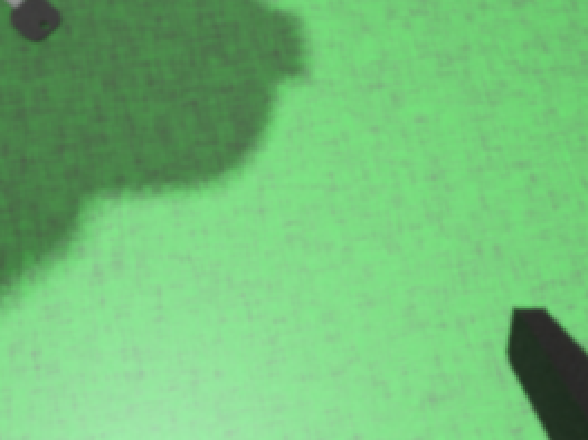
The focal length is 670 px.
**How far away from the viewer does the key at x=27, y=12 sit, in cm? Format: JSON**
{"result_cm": 27.9}

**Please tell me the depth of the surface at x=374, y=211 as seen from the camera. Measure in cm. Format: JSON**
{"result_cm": 31.2}

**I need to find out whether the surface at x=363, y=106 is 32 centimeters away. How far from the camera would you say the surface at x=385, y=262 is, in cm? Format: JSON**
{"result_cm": 31}

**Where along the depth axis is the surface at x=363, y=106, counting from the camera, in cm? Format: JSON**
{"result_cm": 31.7}

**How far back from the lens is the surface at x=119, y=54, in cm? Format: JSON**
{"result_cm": 29}

